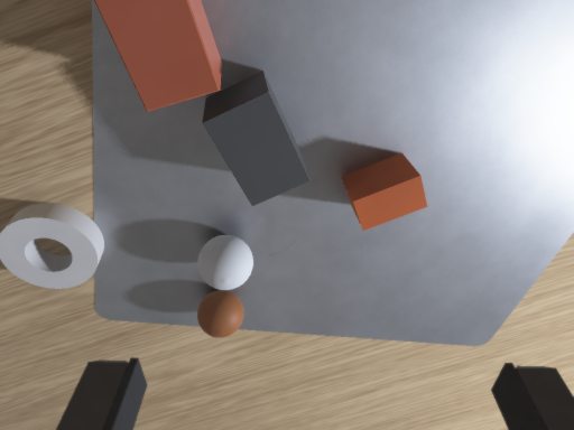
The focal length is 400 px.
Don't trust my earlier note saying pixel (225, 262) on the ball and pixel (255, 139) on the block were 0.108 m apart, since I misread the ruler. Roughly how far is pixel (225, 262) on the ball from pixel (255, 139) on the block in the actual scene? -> ~0.101 m
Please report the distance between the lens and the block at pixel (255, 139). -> That's 0.234 m.
